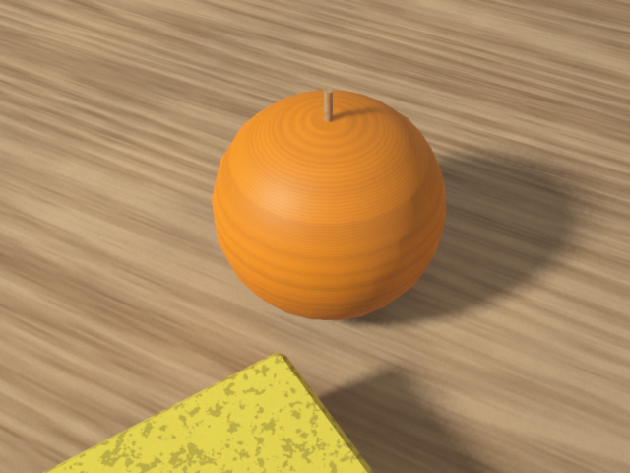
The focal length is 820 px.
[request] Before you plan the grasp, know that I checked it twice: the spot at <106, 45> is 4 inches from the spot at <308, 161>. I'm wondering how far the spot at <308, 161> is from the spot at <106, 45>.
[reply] 4 inches
